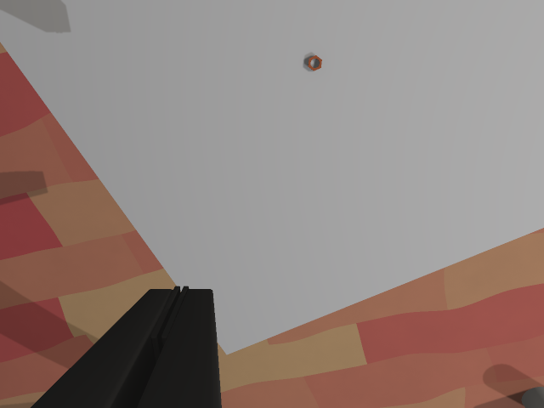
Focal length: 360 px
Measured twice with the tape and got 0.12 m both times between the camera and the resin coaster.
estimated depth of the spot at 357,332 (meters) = 0.354
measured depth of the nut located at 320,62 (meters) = 0.266
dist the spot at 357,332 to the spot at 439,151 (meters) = 0.188
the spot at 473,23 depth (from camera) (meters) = 0.254
